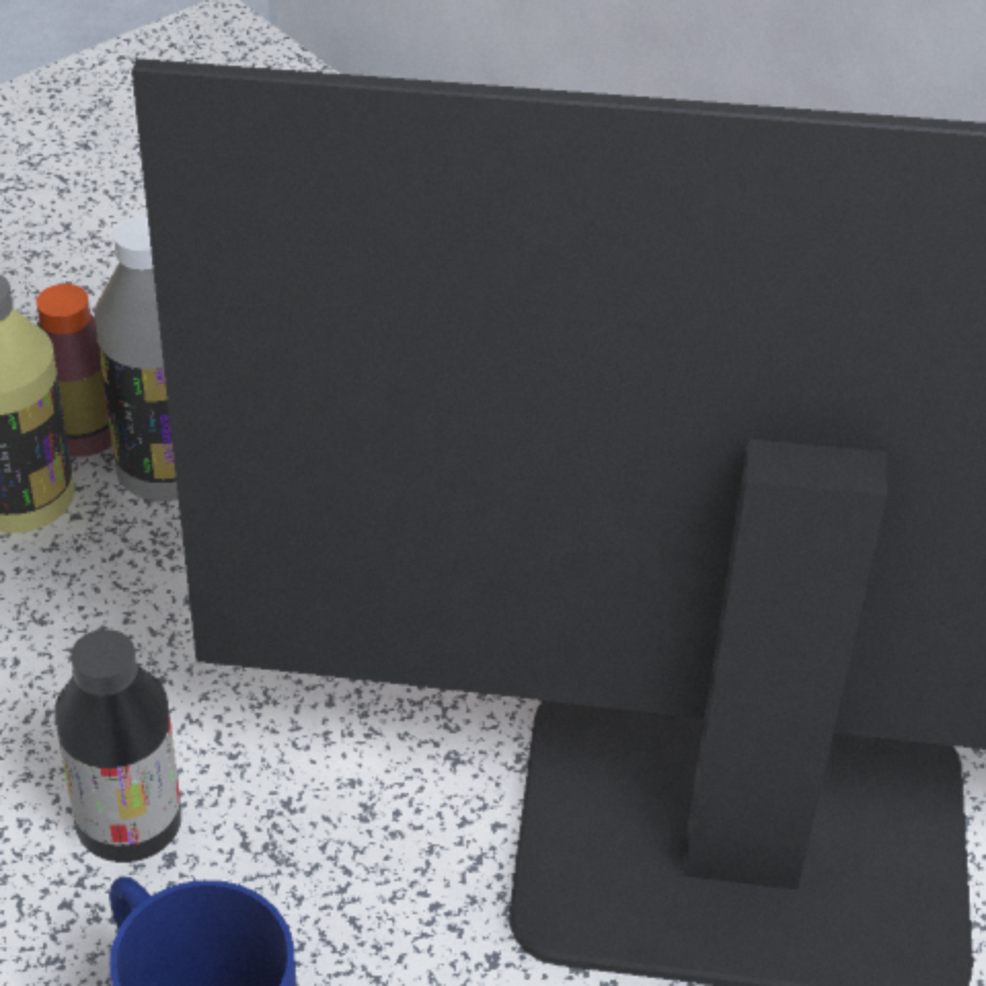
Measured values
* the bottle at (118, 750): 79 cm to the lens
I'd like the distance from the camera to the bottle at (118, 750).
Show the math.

Distance = 79.0 cm (given)
So the depth is 79.0 cm.
